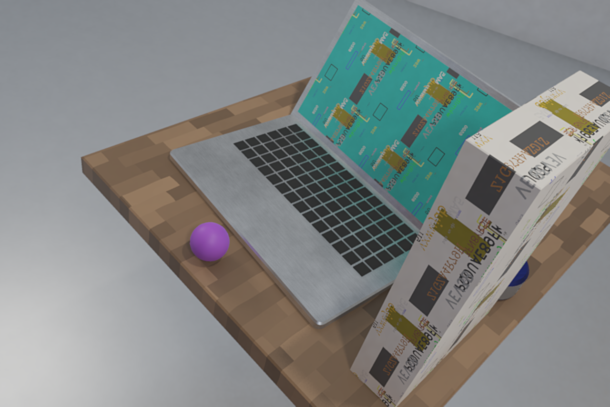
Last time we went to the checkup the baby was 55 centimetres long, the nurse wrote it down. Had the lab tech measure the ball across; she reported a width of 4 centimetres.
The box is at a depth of 36 centimetres.
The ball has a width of 4 centimetres.
